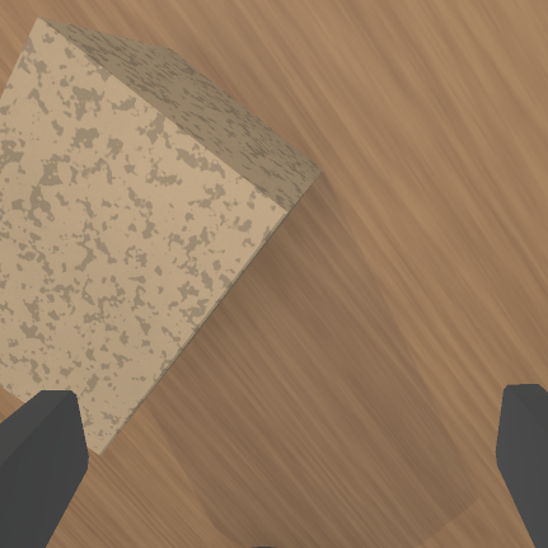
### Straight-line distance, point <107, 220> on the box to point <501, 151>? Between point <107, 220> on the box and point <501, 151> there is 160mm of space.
160mm

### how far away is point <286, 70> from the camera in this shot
roughly 210mm

